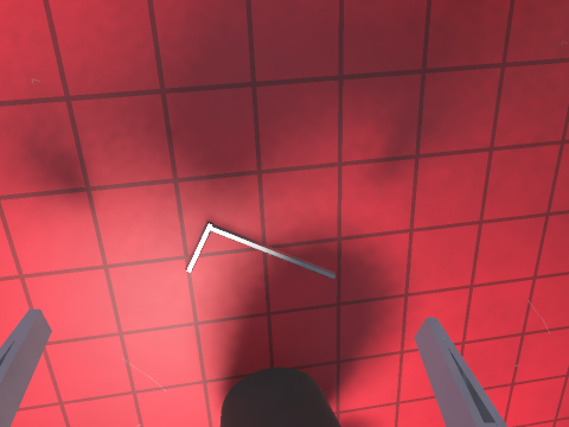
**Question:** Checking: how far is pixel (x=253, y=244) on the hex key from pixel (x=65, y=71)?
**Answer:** About 9.1 cm.

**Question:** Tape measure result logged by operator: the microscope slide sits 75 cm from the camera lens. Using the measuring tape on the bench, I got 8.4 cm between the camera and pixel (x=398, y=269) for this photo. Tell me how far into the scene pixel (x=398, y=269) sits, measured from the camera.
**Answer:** 8.4 cm.

